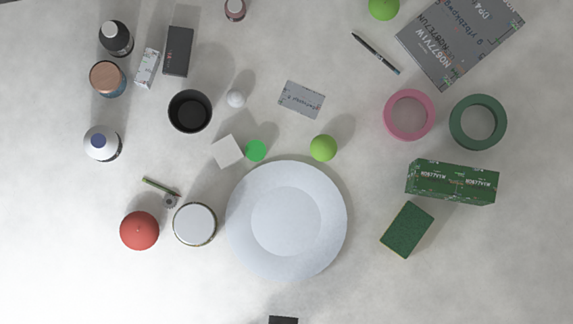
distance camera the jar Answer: Roughly 11.2 ft from the viewpoint.
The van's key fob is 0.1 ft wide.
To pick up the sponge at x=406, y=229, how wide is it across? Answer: 0.2 ft
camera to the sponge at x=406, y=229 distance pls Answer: Depth: 11.5 ft.
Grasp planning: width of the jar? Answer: About 0.3 ft across.
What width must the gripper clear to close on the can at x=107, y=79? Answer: About 0.2 ft.
